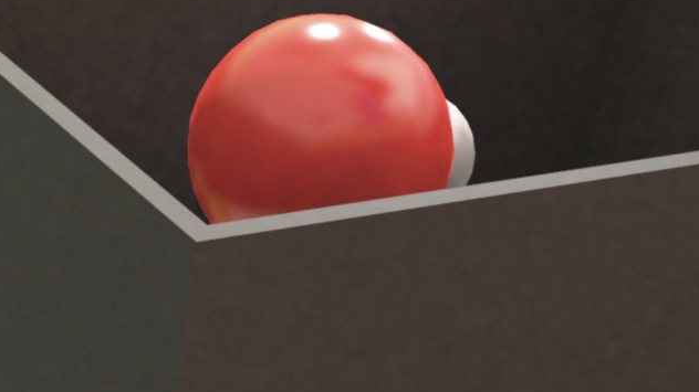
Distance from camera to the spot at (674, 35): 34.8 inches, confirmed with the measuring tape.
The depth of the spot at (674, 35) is 34.8 inches.
